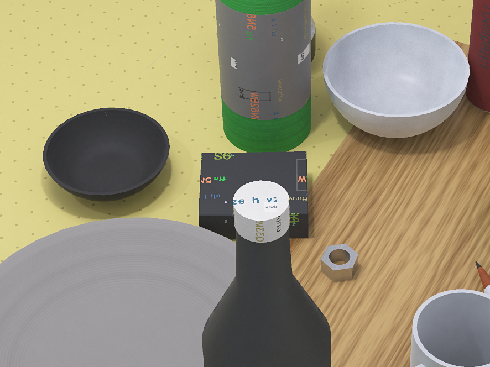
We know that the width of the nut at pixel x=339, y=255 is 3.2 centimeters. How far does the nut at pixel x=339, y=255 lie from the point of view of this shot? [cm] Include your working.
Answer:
True size = 3.2 cm (given)
Endpoints: (321, 262), (358, 262)
Size in pixels = 358 - 321 = 37 px
Focal length: about 1500 px
Depth = focal length * true size / size in pixels = 1500 * 3.2 / 37 = 129.7 cm
